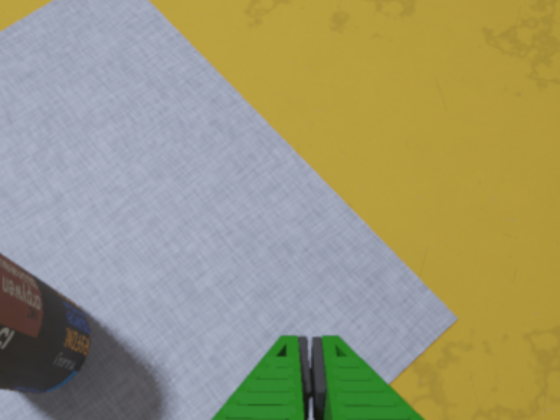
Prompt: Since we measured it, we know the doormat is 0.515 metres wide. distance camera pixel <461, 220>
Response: The camera is 0.338 metres from pixel <461, 220>.

